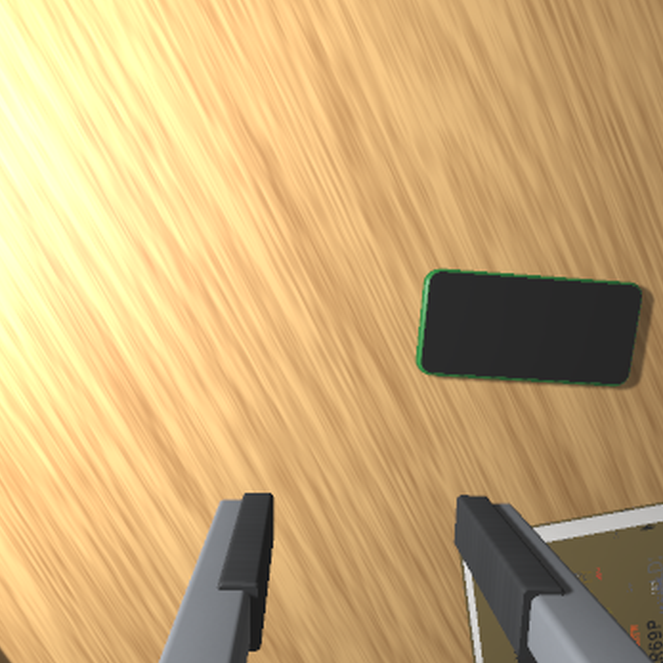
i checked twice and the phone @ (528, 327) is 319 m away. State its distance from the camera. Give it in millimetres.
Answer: Roughly 319 millimeters. The 319 m figure must have the wrong number or unit.
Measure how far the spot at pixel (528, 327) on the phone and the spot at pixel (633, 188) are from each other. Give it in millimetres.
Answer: The distance is about 120 millimeters.
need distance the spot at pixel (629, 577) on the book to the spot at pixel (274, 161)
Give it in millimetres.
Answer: Around 386 millimeters.
